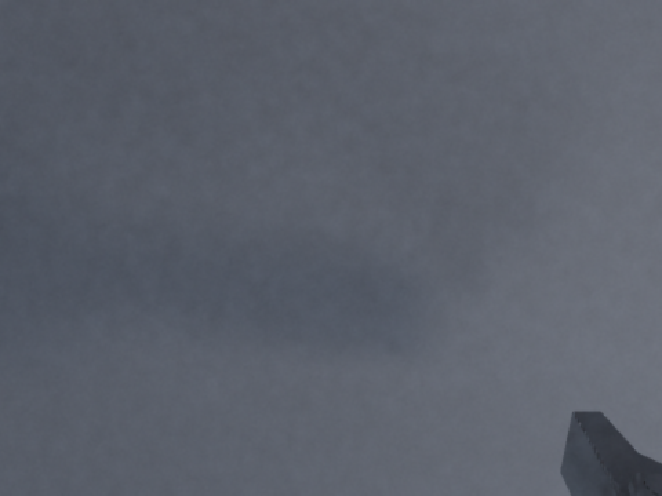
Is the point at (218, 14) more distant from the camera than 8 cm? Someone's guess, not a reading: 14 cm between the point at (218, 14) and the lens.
yes
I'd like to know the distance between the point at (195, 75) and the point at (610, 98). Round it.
They're about 8 cm apart.
